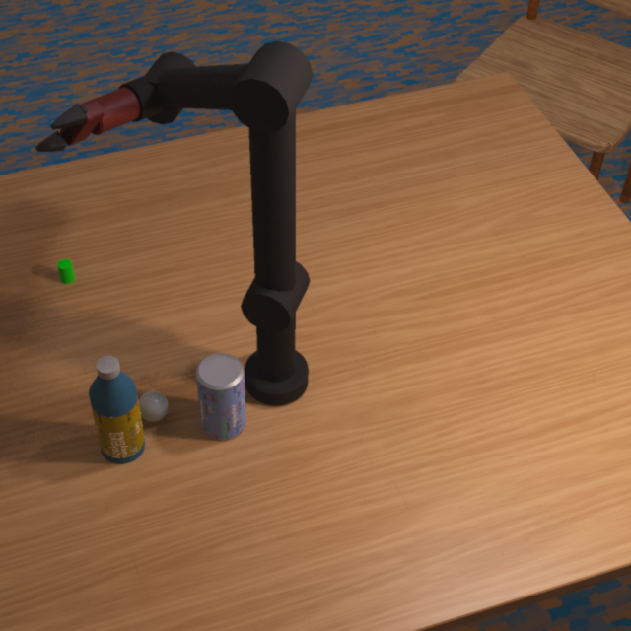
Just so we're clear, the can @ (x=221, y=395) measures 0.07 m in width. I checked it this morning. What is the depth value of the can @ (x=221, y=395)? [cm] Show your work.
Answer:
Physical size = 7.0 cm (from the question)
Edges: (198, 397), (243, 395)
Size in the image = sqrt((243 - 198)^2 + (397 - 395)^2) = 45 px
Focal length: about 1080 px
Depth = focal length * physical size / size in the image = 1080 * 7.0 / 45 = 168.0 cm
